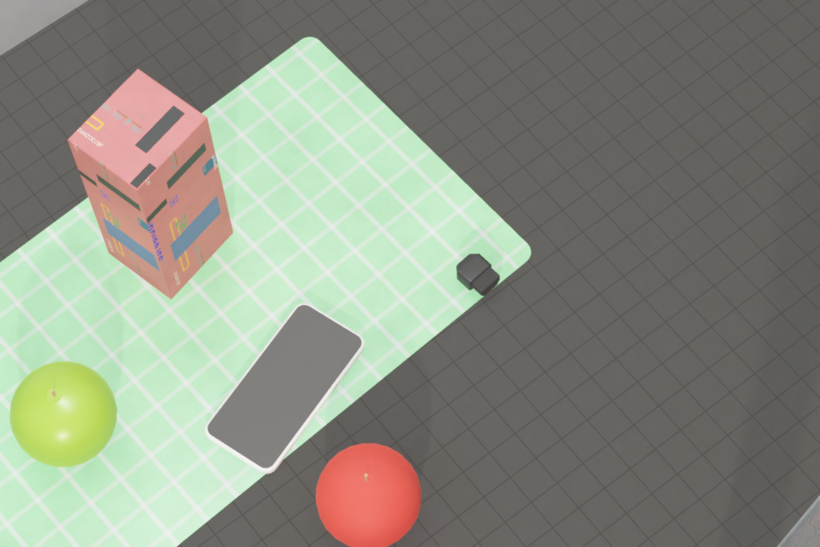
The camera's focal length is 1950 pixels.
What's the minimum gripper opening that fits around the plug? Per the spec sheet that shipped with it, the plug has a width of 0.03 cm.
That 0.03 cm doesn't fit this picture. I'd estimate 0.03 m.

